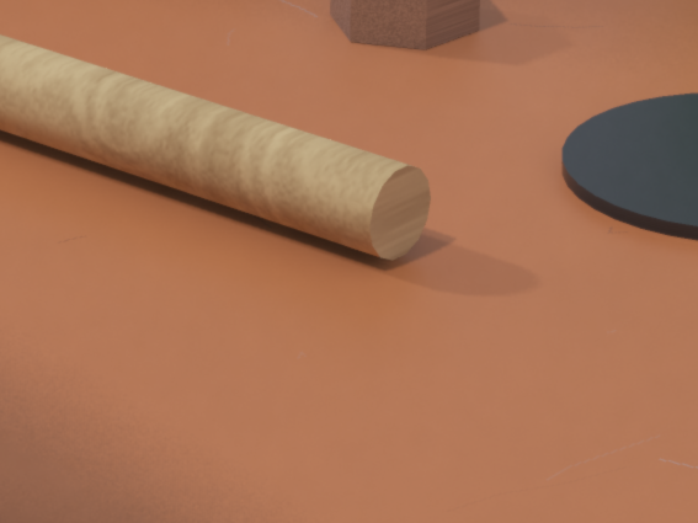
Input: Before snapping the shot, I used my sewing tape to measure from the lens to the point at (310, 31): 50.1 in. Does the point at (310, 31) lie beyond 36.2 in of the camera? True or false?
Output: True.
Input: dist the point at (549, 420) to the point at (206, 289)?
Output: It comes to 4.3 in.
